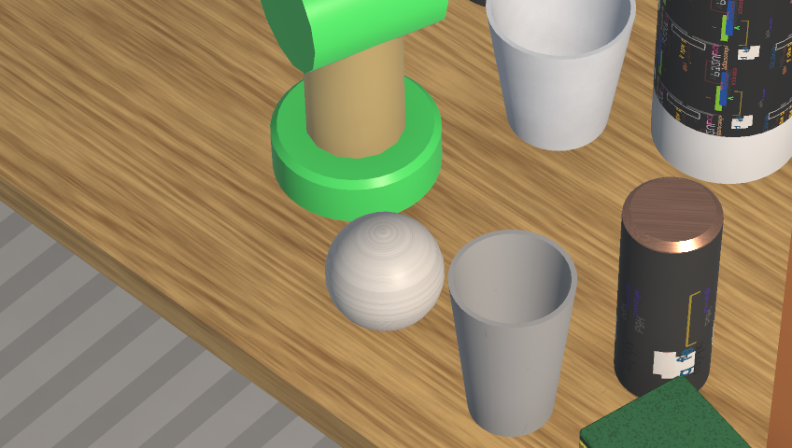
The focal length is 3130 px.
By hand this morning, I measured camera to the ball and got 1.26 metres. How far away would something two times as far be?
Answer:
2.52 metres
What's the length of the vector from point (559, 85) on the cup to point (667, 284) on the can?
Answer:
about 0.14 metres
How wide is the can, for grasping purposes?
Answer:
about 0.04 metres
